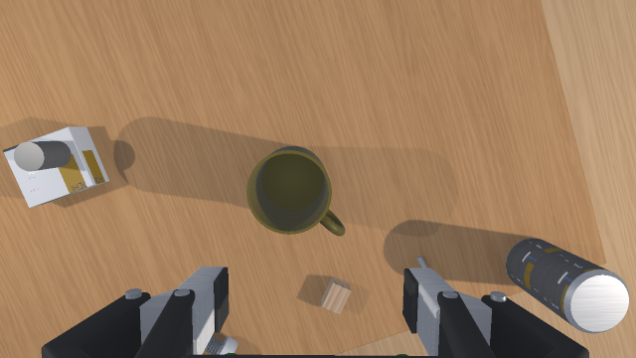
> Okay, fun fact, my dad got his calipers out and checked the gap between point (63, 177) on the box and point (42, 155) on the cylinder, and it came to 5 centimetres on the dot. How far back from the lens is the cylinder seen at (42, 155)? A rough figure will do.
Roughly 36 centimetres
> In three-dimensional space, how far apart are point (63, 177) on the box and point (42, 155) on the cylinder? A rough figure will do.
5 centimetres
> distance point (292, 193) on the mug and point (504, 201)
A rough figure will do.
Roughly 25 centimetres
